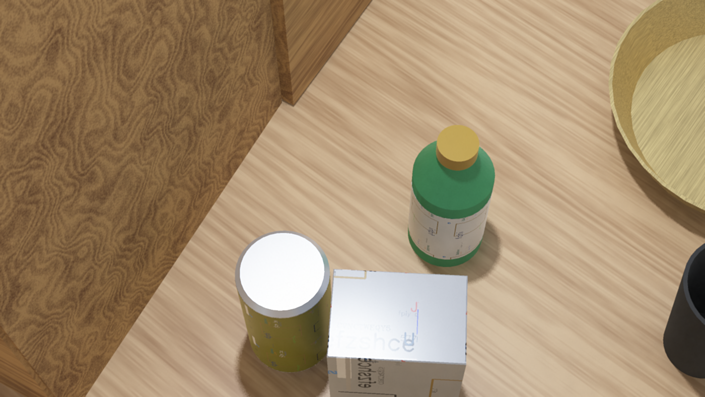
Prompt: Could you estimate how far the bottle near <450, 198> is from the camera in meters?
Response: 0.828

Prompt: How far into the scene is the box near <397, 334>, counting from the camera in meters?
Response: 0.721

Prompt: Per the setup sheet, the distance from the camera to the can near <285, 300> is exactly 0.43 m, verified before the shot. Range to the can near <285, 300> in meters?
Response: 0.43

